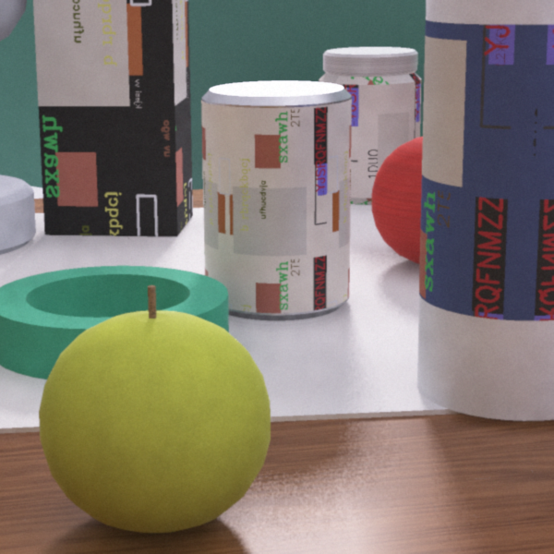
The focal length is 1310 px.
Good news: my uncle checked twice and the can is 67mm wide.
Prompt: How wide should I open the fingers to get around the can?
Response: 67mm.

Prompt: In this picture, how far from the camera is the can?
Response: 577mm.

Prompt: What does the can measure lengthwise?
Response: 111mm.

